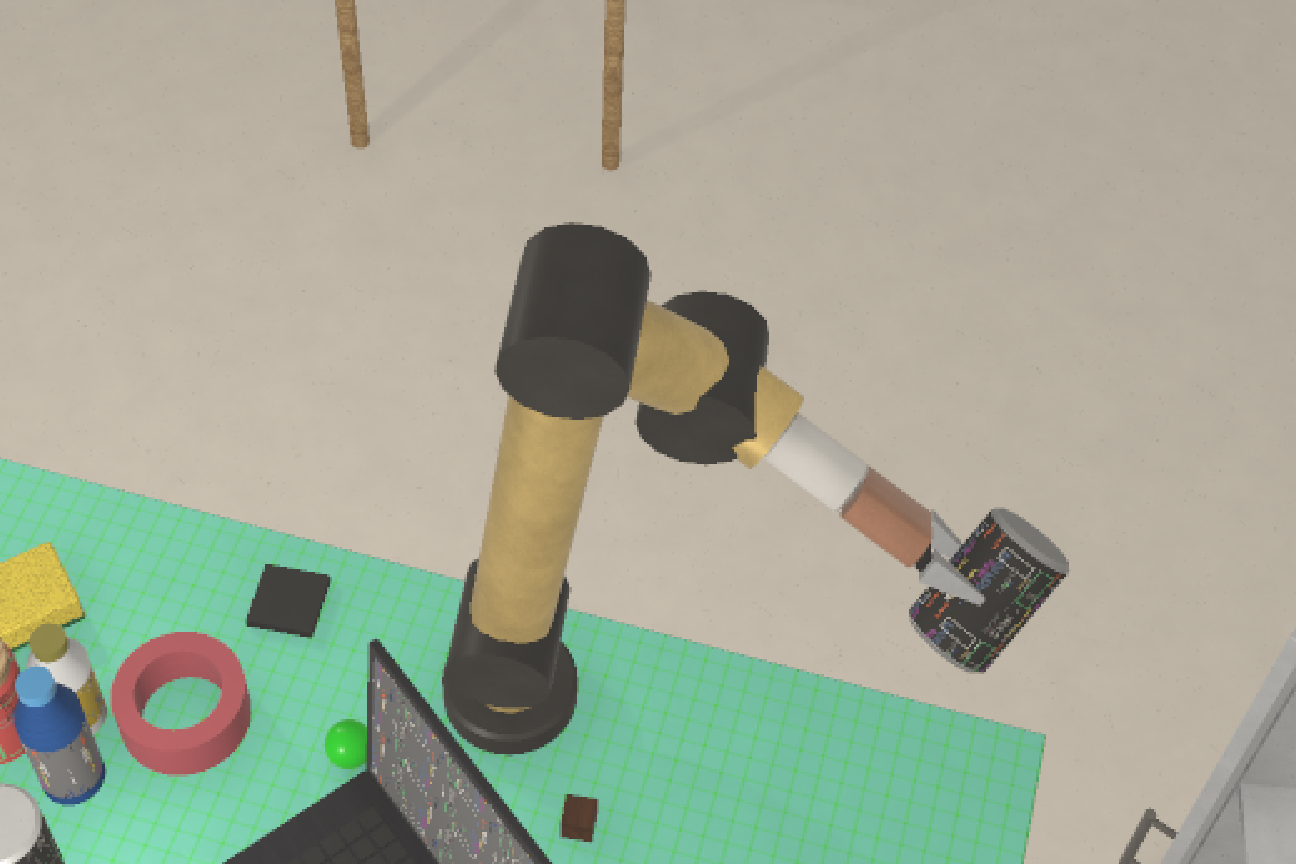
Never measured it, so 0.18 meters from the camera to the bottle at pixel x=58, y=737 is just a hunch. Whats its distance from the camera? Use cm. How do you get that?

Physical size ≈ 5.3 cm
Endpoints: (26, 746), (88, 721)
Size in the image = √((88 − 26)² + (746 − 721)²) = 67 px
Focal length ≈ 2060 px
Depth = focal length × physical size / size in the image = 2060 × 5.3 / 67 = 163.0 cm
